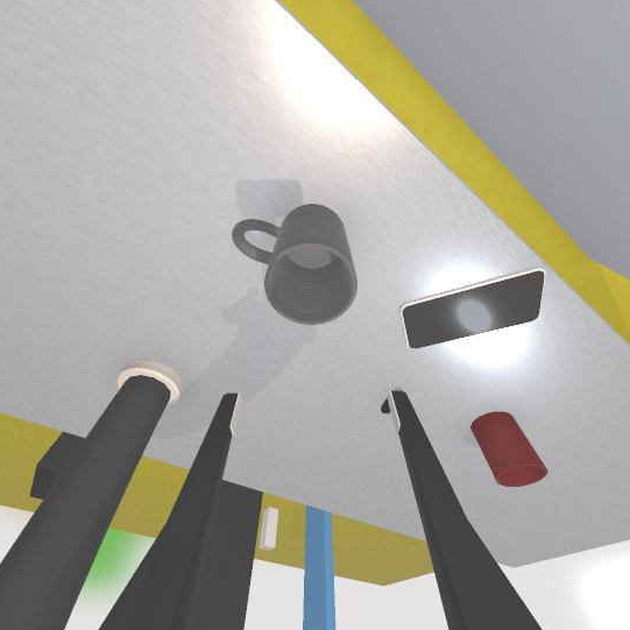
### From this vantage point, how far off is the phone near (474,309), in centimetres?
Approximately 34.2 centimetres.

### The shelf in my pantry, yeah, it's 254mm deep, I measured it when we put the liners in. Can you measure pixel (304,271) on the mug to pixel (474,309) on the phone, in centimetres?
Approximately 21.1 centimetres.

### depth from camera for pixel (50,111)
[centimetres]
Approximately 23.6 centimetres.

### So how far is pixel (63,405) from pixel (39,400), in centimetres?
Approximately 3.6 centimetres.

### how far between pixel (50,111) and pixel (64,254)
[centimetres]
Approximately 14 centimetres.

